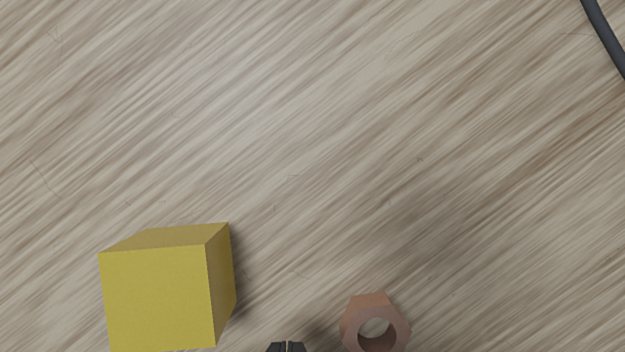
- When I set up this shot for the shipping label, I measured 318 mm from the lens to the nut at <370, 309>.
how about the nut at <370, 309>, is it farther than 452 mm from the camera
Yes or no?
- no
